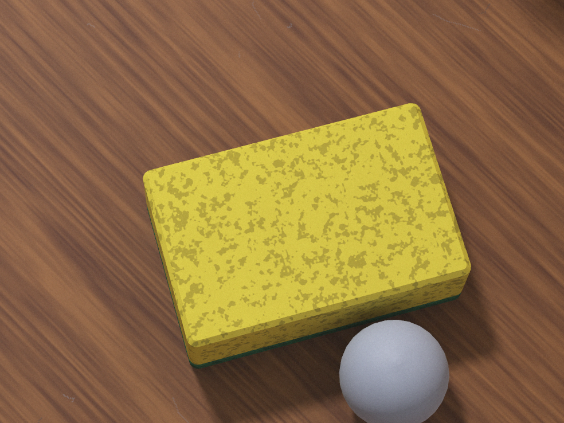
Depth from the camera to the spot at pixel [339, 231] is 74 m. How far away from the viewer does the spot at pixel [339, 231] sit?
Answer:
It looks closer to 74.4 centimeters, so I'd double-check that 74 m.
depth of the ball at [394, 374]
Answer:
About 72.4 centimeters from the camera.
